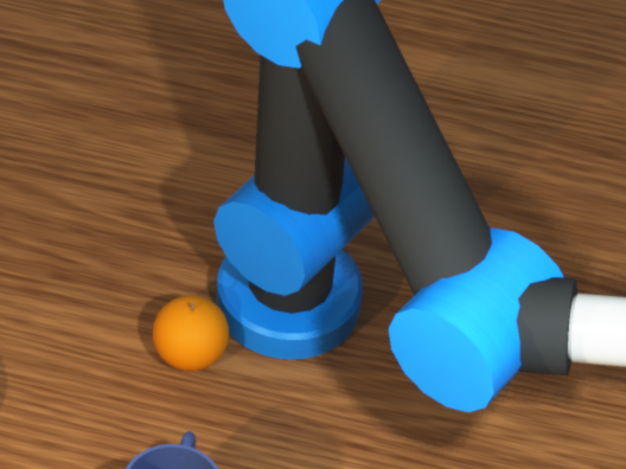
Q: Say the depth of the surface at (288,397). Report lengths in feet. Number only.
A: 8.8
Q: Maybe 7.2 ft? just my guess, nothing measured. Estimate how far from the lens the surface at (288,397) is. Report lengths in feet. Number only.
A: 8.8
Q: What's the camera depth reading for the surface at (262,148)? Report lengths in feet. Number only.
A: 8.4
